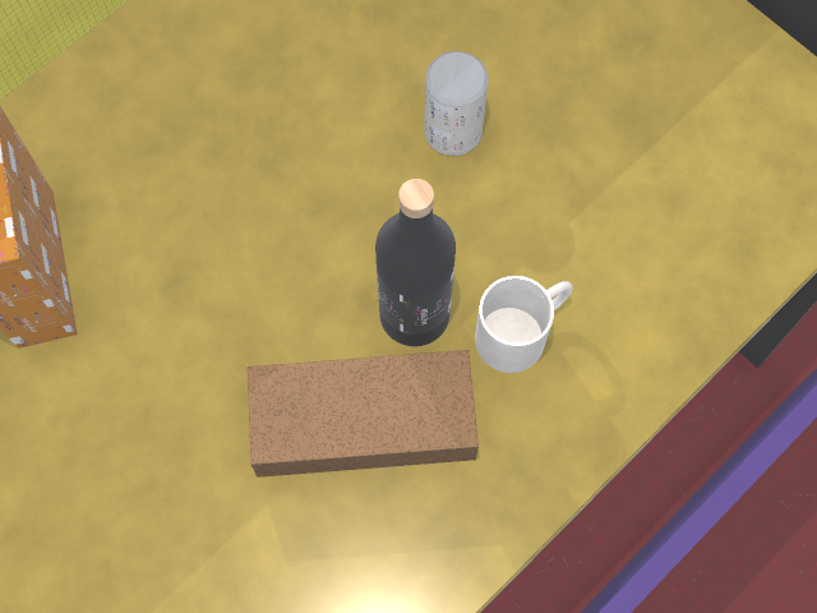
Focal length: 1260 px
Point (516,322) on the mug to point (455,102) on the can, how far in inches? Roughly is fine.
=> 10
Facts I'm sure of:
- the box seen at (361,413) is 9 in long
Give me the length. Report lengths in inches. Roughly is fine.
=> 9
